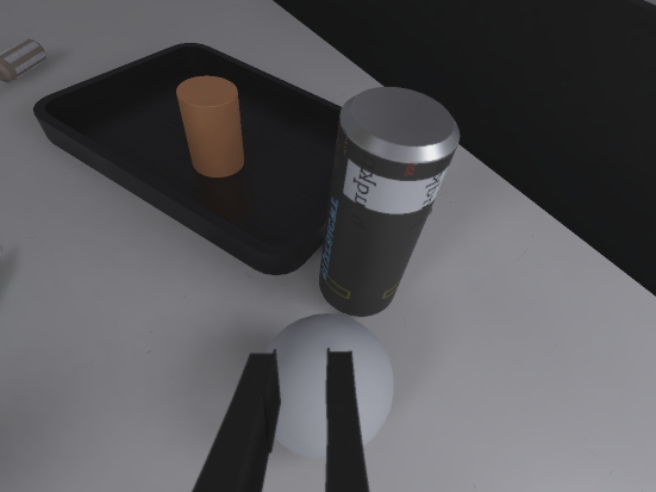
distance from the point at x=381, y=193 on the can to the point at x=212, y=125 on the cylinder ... 6.7 inches
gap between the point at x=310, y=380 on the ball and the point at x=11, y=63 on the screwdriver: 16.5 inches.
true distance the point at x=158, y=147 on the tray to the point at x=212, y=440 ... 9.6 inches
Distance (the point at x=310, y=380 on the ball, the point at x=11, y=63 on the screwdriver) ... 16.5 inches
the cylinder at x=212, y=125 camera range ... 11.1 inches
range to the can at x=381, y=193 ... 6.5 inches
